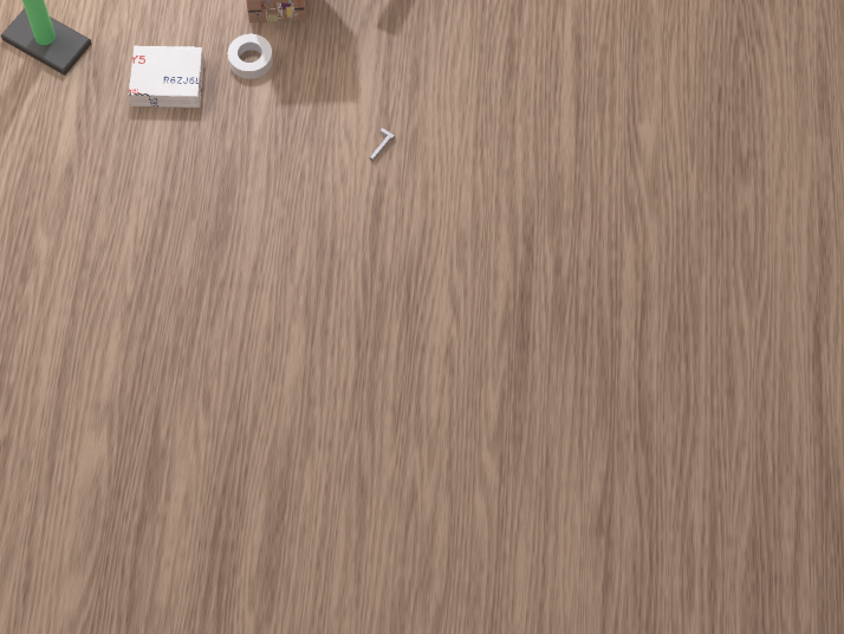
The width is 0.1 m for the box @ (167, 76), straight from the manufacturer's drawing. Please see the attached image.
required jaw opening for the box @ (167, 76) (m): 0.1
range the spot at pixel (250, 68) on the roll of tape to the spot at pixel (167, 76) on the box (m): 0.1
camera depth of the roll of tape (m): 2.5
